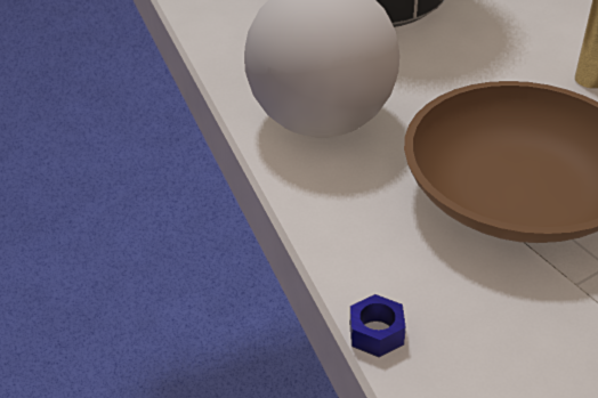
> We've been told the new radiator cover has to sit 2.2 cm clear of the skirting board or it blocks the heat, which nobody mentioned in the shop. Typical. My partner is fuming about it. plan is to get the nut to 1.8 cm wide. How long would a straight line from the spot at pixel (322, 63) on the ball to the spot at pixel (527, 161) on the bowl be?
about 8.4 cm
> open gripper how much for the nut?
about 1.7 cm
